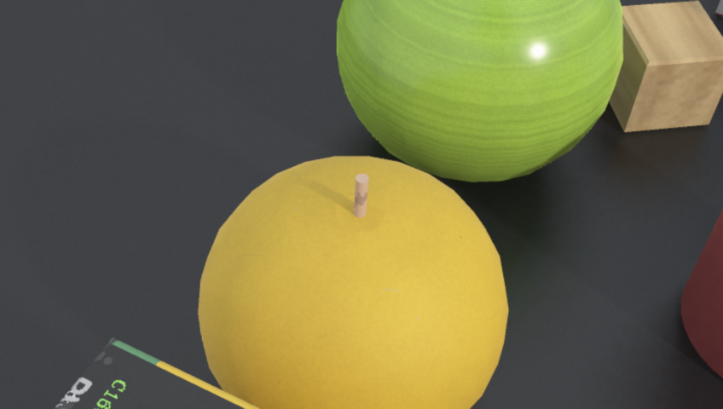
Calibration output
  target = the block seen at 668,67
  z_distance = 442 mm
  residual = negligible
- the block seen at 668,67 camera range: 442 mm.
